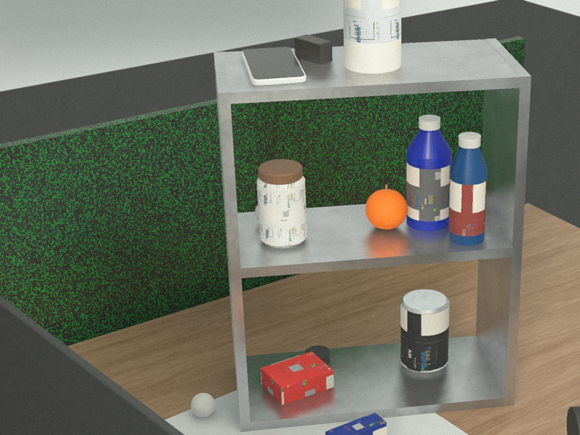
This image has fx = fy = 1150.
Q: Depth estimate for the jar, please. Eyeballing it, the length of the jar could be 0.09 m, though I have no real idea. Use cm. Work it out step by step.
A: Physical size ≈ 12.1 cm
Edges: (279, 159), (284, 247)
Size in the image = √((284 − 279)² + (247 − 159)²) = 88 px
Distance = focal length × physical size ÷ size in the image = 1150 × 12.1 ÷ 88 = 158.1 cm
